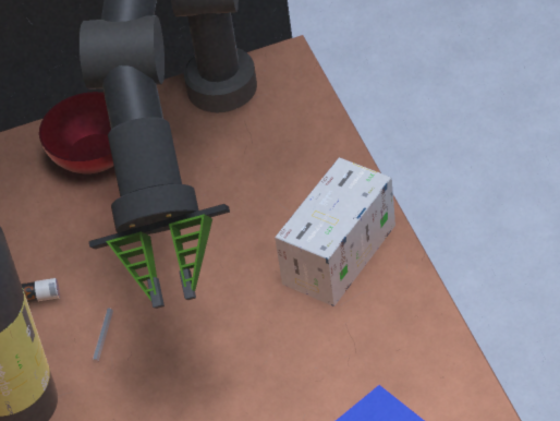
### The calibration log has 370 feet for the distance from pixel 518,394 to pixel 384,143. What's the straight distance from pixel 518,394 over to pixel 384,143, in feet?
370 feet can't be right. It looks like about 1.8 feet.

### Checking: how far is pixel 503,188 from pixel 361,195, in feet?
3.3 feet

